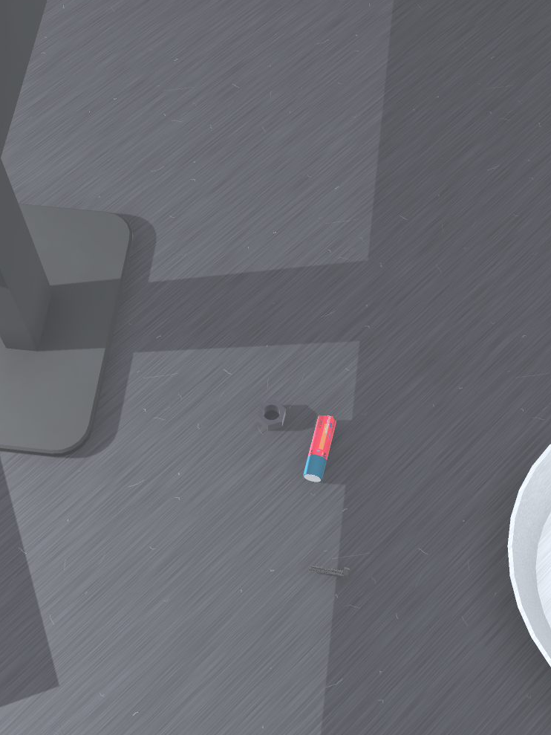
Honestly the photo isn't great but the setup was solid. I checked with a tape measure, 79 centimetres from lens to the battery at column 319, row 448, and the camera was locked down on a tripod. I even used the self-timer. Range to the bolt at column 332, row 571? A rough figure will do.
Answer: ~76 centimetres
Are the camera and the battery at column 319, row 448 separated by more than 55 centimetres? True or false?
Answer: true
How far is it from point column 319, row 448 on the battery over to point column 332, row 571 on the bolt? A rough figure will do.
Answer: ~9 centimetres
